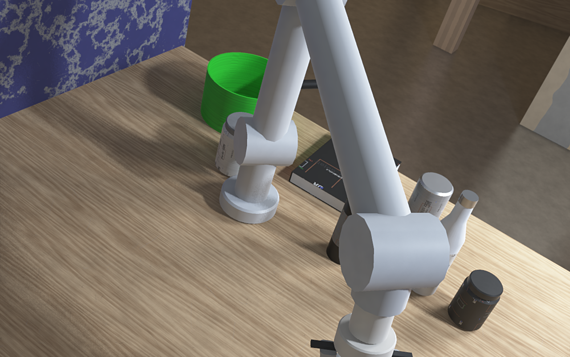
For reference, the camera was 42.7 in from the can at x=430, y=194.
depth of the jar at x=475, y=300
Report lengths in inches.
The depth is 37 in.

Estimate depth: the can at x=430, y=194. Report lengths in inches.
42.7 in.

